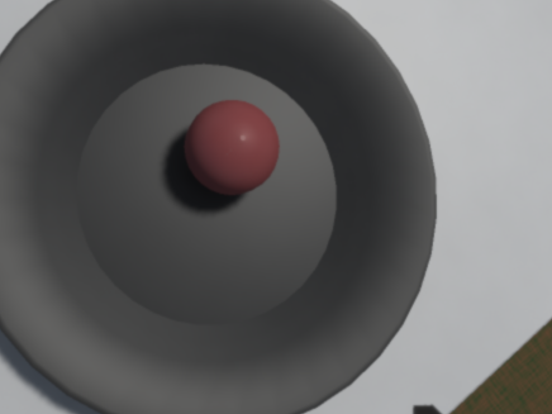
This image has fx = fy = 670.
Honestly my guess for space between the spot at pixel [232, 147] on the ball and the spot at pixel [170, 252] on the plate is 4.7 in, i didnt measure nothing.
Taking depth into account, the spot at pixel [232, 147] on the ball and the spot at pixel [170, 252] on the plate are 2.5 in apart.
